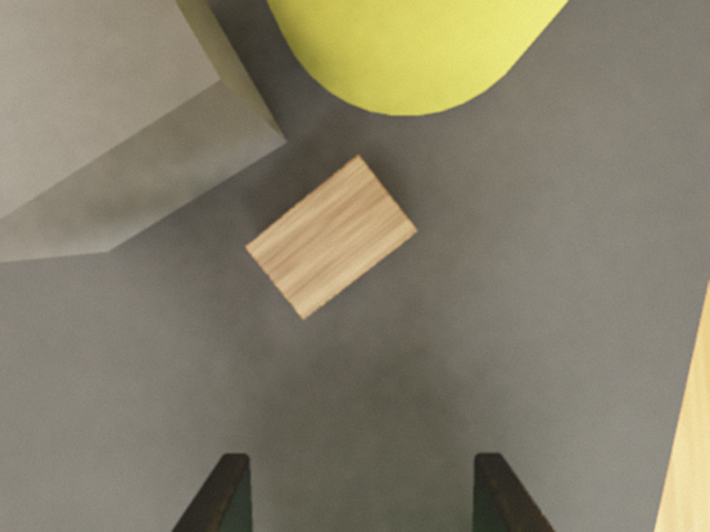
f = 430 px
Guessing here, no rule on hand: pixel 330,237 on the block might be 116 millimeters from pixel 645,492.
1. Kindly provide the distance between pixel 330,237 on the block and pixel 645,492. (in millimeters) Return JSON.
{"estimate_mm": 124}
